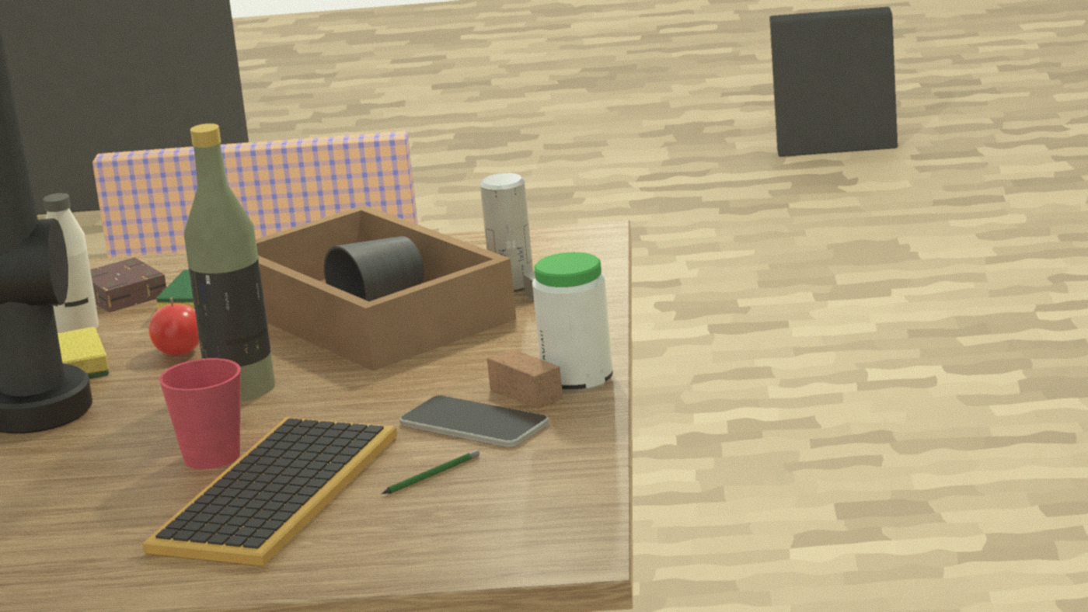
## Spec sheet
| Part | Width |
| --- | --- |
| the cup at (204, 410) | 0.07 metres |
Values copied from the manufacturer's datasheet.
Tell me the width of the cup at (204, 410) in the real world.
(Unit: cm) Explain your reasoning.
Real size ≈ 7.0 cm (from the question)
So the width is 7.0 cm.
